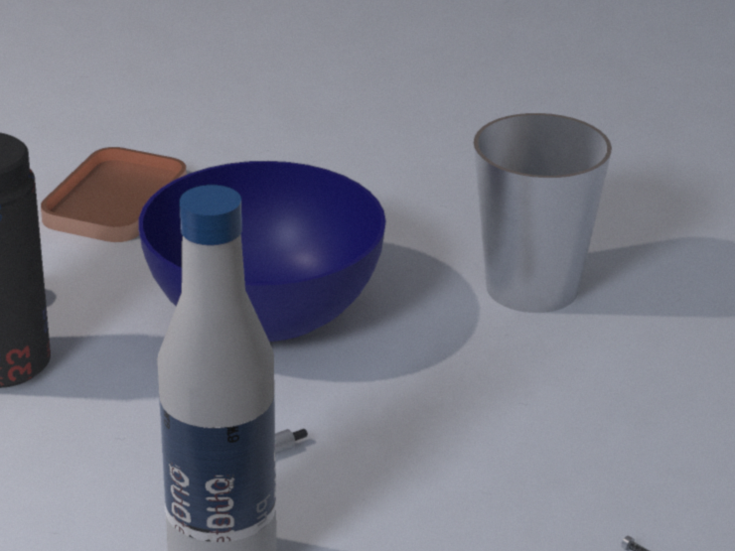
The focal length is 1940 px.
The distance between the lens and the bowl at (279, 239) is 133 cm.
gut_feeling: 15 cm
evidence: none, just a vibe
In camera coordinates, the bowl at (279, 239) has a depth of 133 cm.
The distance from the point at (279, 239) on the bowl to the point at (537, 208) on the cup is 19 cm.
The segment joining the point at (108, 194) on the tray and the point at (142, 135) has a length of 10 cm.
